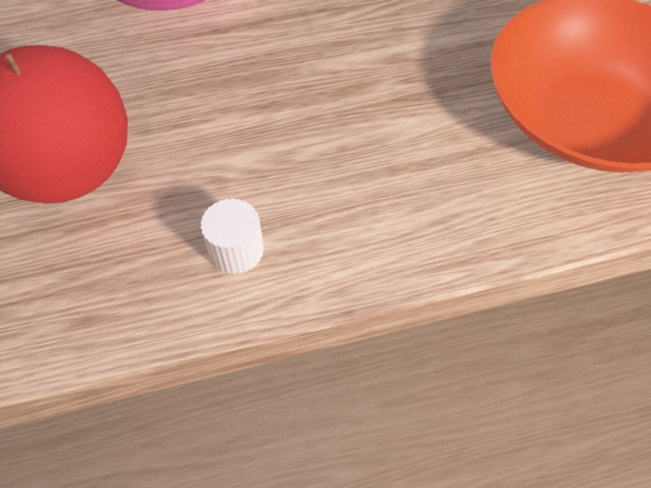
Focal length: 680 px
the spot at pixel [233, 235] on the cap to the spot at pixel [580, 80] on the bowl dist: 22.7 cm
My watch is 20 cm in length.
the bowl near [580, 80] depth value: 39.5 cm
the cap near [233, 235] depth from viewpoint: 31.6 cm
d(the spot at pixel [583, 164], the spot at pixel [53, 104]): 25.4 cm
